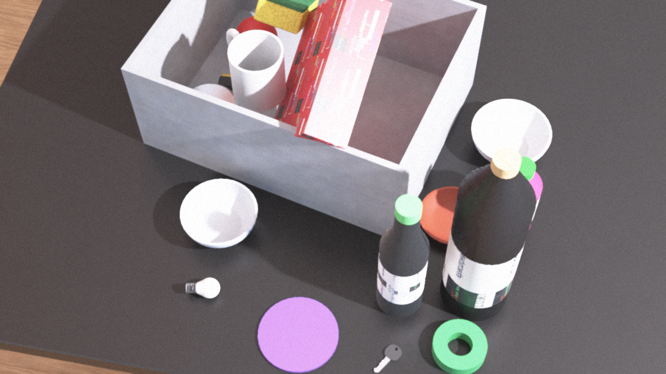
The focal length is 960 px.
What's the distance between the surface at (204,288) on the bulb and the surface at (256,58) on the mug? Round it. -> It comes to 13in.
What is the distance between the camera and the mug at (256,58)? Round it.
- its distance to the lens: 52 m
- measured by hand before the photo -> About 52in, going by the photo. Is 52 m a typo?
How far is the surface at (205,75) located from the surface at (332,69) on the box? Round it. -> That's roughly 14in.
